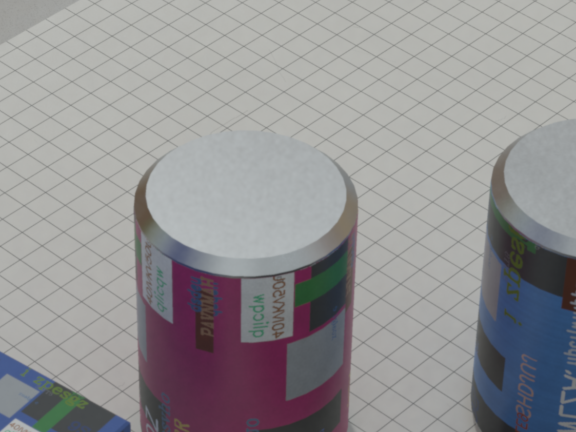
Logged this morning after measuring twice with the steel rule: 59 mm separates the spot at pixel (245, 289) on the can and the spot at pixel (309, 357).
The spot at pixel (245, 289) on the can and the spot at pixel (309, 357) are 59 mm apart.
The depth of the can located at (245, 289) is 1070 mm.
